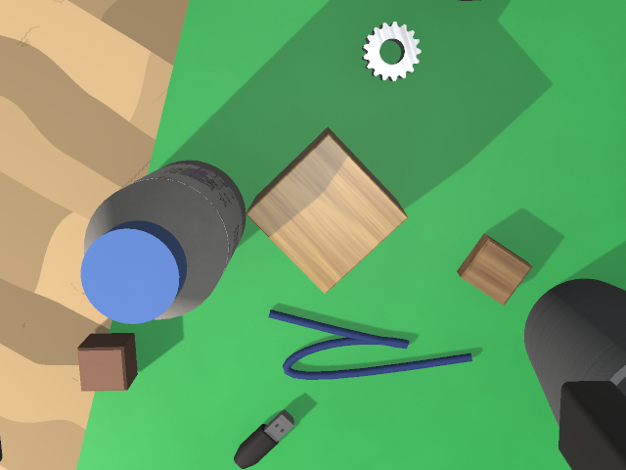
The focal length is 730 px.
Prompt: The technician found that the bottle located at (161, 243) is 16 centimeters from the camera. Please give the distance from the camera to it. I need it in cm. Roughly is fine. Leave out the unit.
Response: 16

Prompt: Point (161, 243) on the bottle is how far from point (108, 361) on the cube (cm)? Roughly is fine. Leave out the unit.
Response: 9

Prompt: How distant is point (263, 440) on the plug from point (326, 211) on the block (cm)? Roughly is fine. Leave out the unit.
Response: 9

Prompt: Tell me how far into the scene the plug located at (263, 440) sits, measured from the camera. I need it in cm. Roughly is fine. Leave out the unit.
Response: 25

